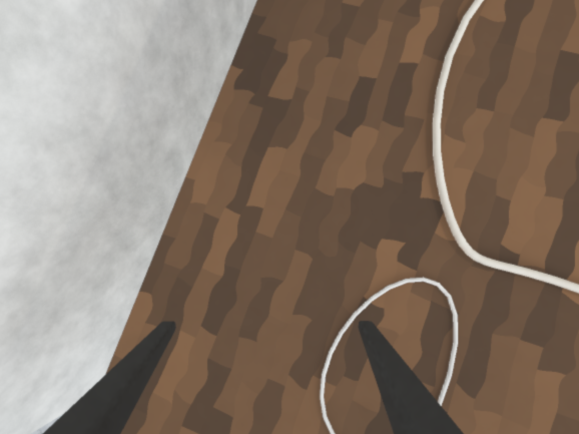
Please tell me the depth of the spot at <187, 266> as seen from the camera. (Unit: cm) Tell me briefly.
26.6 cm from the camera.

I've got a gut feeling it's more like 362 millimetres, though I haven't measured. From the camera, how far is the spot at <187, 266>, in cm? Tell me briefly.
26.6 cm or so.

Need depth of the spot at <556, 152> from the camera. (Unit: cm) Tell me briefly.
It's about 24.2 cm away.

